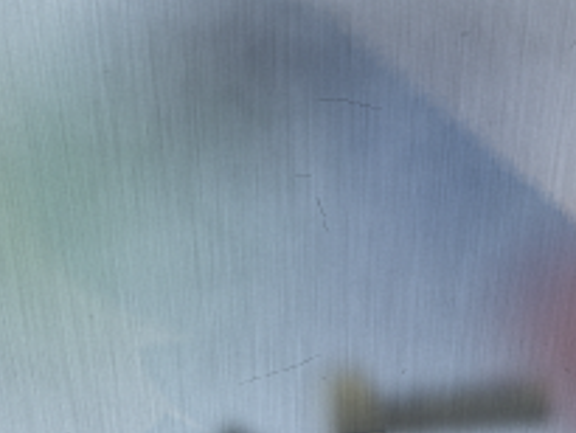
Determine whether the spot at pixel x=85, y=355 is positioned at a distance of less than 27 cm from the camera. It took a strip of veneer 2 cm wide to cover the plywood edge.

Yes

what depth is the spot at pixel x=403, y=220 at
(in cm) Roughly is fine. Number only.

22

